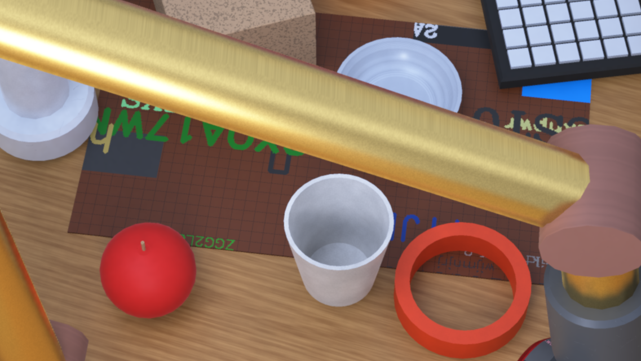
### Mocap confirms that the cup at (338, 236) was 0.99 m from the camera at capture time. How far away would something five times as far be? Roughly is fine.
4.95 m.

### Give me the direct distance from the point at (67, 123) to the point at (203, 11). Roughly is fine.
0.1 m.

